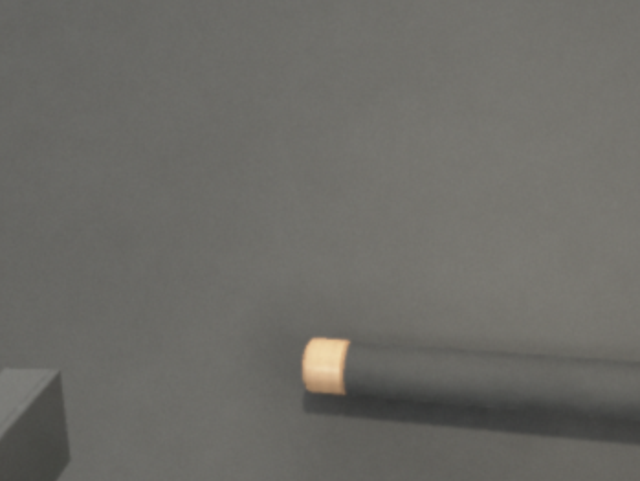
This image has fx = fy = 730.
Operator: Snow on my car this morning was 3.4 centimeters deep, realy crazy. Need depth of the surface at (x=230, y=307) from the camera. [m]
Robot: approximately 0.198 m
